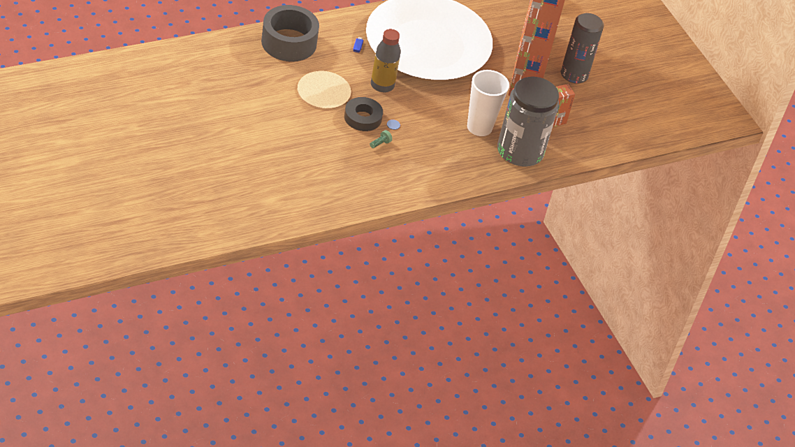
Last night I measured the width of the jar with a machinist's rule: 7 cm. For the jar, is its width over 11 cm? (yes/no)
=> No.
